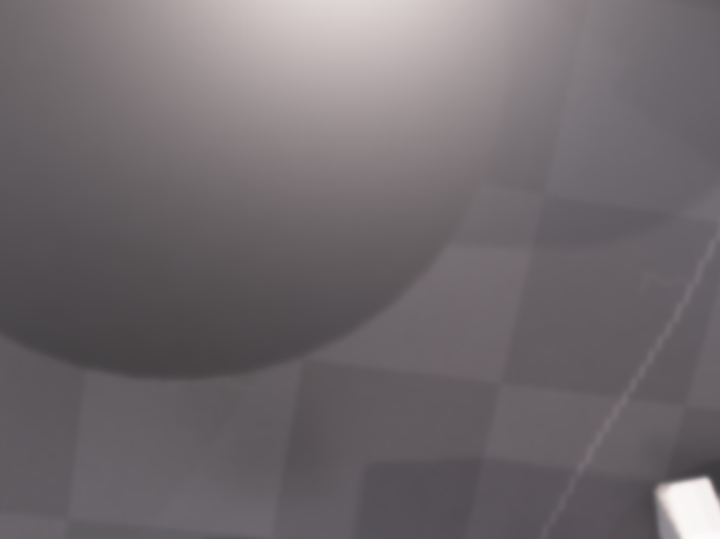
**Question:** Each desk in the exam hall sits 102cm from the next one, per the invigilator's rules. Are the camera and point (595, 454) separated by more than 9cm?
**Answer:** yes

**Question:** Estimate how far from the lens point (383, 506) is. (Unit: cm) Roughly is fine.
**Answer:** Looks like 11cm.

